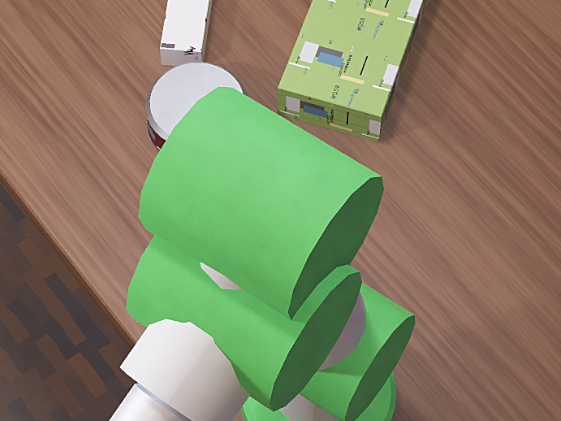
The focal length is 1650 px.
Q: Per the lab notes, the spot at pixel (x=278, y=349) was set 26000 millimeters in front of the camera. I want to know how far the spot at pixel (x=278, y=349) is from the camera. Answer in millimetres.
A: I think there's been a mix-up: it looks like 847 millimeters, not 26000 millimeters.
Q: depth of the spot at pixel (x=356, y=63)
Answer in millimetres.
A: Somewhere near 1362 millimeters.
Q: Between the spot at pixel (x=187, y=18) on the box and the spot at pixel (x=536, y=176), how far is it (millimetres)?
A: Somewhere around 322 millimeters.
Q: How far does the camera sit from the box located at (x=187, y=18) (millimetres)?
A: Somewhere near 1401 millimeters.
